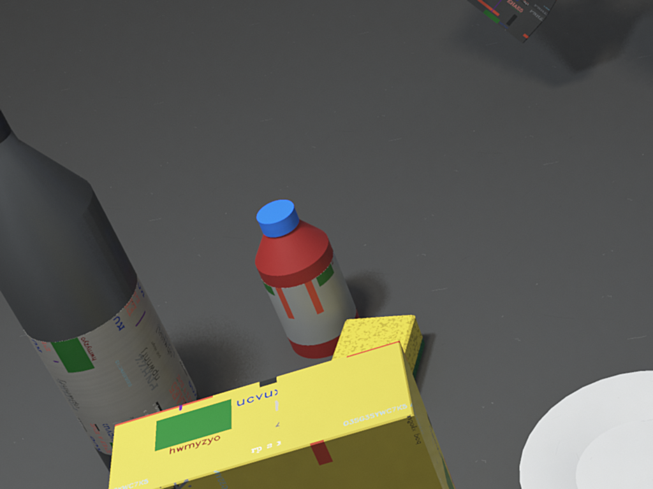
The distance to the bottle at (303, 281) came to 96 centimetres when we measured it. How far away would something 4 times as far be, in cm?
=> 384 centimetres
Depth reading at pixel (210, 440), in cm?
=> Roughly 65 centimetres
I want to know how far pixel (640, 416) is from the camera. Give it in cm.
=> Roughly 84 centimetres
